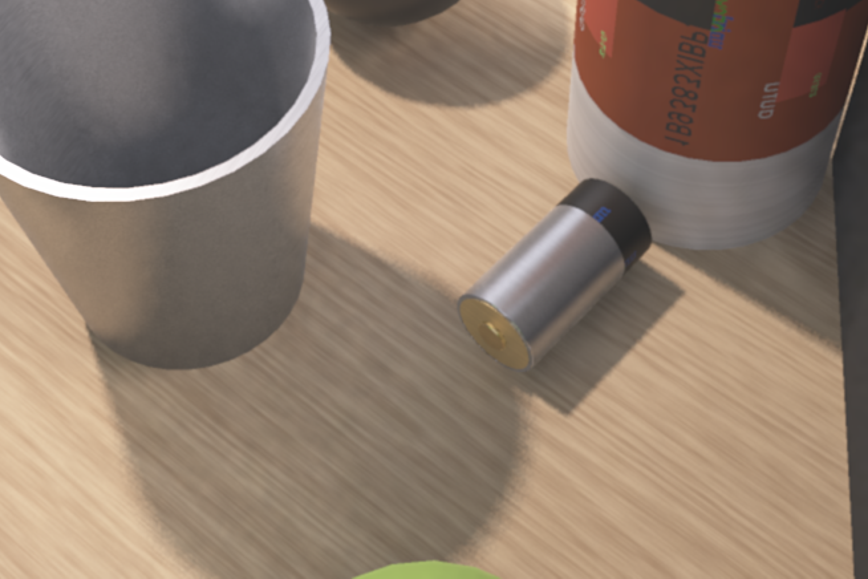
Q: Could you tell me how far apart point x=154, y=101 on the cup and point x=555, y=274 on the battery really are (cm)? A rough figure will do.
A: About 12 centimetres apart.
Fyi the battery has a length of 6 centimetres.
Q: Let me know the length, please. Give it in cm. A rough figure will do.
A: 6 centimetres end to end.
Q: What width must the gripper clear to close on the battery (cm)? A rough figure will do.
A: 3 centimetres wide.
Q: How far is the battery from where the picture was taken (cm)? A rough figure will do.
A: It's 45 centimetres away.
